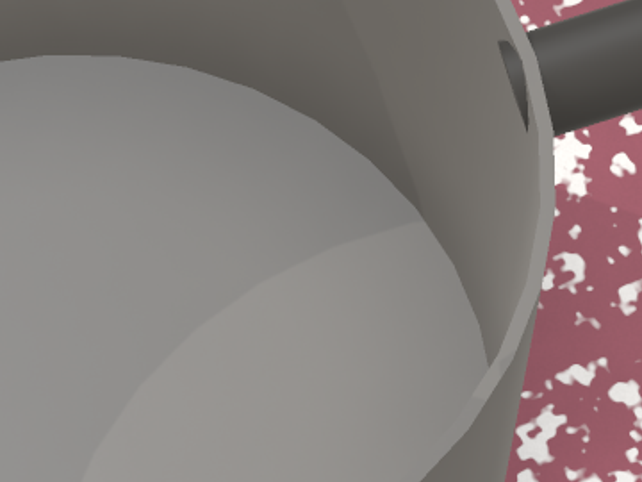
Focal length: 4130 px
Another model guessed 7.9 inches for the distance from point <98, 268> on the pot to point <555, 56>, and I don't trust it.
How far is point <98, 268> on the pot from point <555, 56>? 5.8 inches
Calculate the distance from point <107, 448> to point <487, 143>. 4.4 inches
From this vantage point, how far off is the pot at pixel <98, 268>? 36.5 inches
